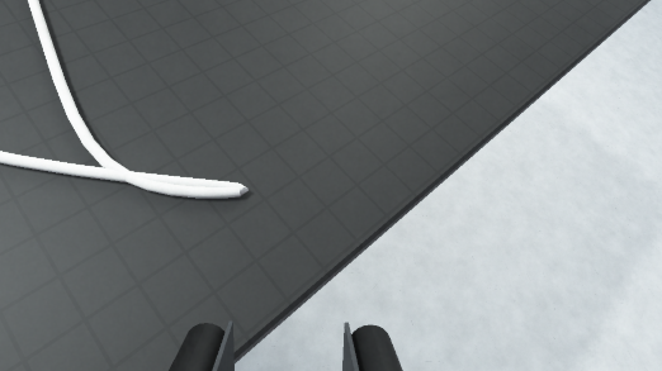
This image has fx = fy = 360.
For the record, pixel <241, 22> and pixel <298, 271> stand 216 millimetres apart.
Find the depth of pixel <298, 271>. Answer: Depth: 204 millimetres.
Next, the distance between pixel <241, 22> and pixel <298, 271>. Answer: It's 216 millimetres.
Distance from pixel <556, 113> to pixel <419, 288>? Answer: Straight line: 1448 millimetres.
